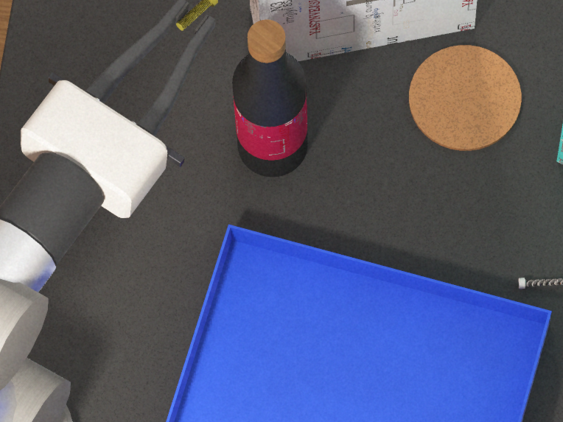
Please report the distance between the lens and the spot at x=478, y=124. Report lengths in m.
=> Somewhere near 2.83 m.
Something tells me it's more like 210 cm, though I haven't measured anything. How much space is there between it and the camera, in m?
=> Looks like 2.83 m.
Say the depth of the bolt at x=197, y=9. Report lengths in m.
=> Looks like 2.61 m.
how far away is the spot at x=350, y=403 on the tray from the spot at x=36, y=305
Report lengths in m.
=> They're about 0.37 m apart.
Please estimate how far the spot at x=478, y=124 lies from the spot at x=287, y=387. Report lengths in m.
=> Straight line: 0.28 m.
